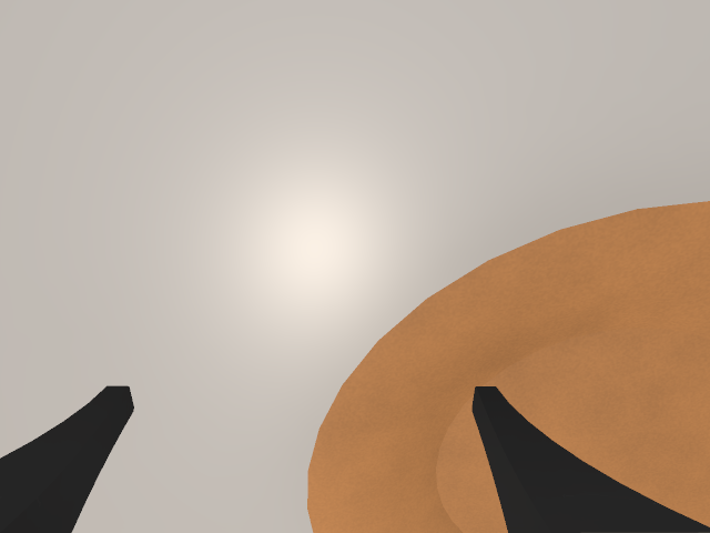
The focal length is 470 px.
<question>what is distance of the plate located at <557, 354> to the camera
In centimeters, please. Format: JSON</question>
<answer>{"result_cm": 12}</answer>
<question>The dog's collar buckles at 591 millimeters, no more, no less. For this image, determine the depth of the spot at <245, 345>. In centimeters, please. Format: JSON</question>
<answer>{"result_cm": 12.4}</answer>
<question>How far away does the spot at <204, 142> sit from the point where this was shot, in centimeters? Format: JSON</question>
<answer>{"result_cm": 10.1}</answer>
